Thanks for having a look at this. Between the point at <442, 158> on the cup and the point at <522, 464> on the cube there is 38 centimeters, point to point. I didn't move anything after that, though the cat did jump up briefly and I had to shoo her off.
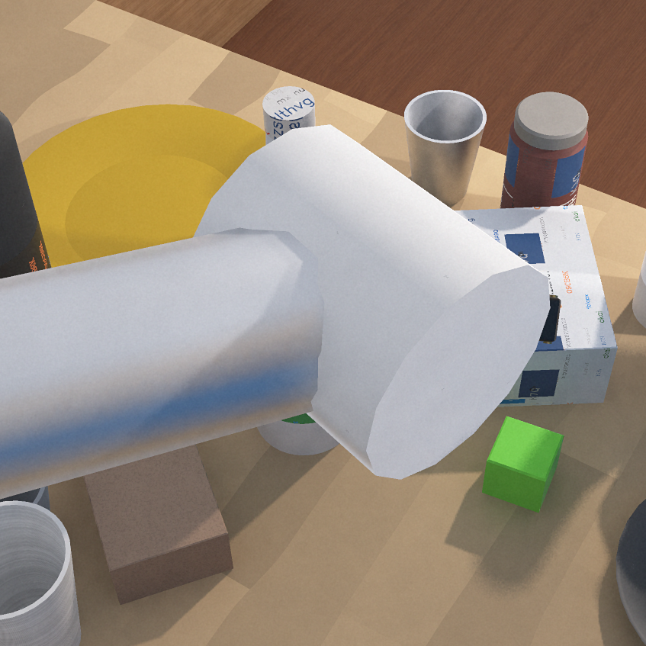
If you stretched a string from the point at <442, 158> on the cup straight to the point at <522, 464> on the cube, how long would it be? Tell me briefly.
Straight line: 38 centimeters.
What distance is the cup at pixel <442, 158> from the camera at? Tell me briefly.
Depth: 131 centimeters.
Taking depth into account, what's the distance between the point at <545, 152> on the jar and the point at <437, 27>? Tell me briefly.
245 centimeters
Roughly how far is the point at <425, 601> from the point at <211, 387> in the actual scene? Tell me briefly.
62 centimeters
